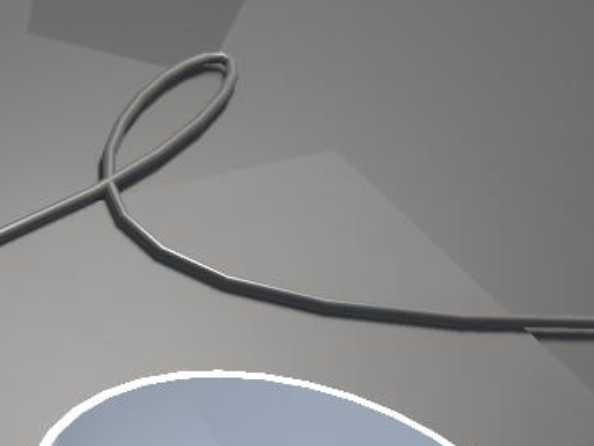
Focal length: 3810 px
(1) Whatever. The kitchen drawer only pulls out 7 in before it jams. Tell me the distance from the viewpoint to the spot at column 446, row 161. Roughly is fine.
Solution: About 55 in.
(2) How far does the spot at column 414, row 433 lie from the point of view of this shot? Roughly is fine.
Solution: About 47 in.
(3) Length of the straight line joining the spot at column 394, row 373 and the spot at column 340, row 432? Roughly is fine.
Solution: About 4 in.
